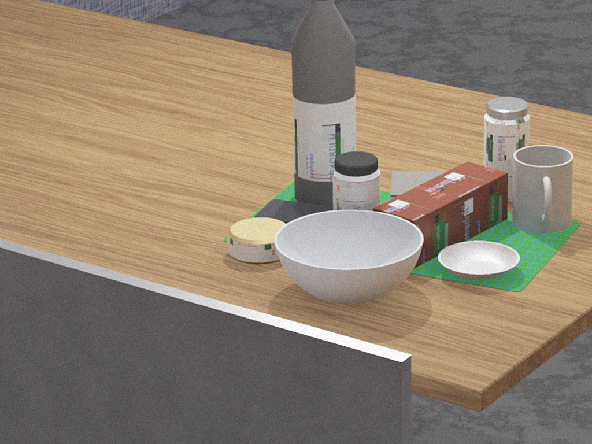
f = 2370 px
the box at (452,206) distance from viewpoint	10.4 ft
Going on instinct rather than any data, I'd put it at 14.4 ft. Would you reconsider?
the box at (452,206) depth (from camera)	10.4 ft
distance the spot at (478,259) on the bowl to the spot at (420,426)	4 ft
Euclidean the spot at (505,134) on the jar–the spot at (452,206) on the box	0.6 ft
